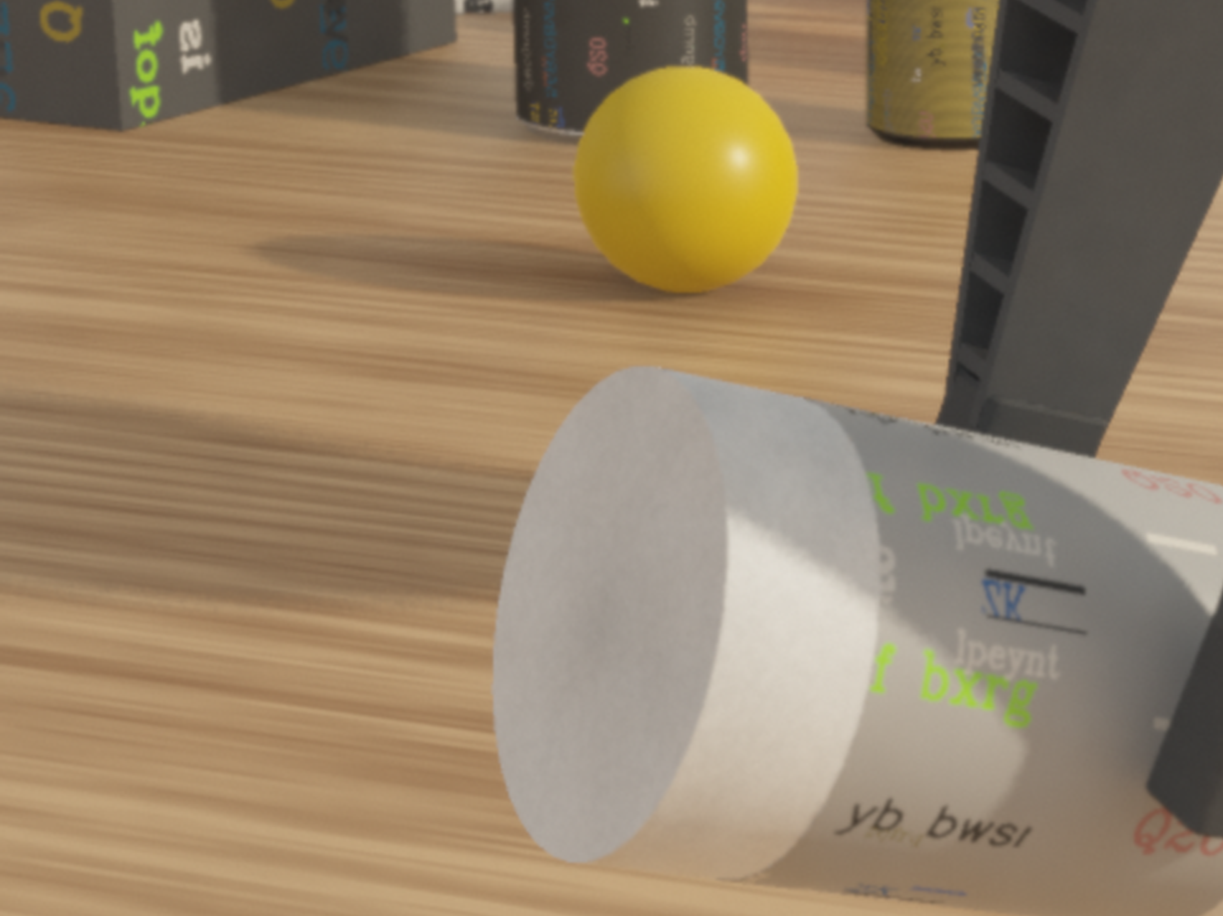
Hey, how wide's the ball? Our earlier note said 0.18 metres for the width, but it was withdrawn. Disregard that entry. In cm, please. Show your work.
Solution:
Depth ≈ 81.6 cm
Edge pixels: (575, 179), (794, 179)
Size in pixels = 794 − 575 = 219 px
Focal length ≈ 3260 px
True size = depth × size in pixels ÷ focal length = 81.6 × 219 ÷ 3260 = 5.5 cm
